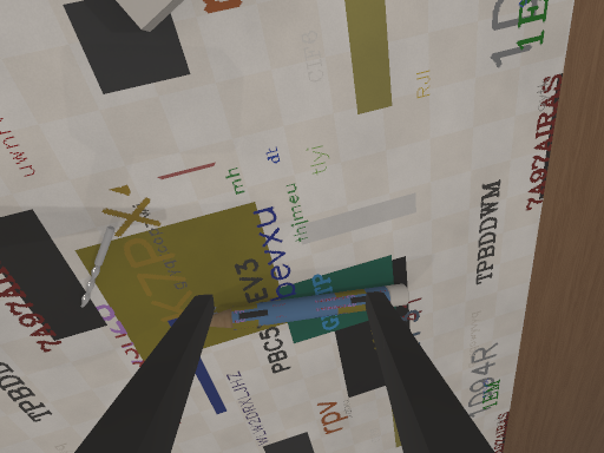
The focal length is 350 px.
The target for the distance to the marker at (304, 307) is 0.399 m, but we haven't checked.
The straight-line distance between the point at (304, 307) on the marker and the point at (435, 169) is 0.116 m.
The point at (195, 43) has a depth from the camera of 0.153 m.
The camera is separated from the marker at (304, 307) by 0.218 m.
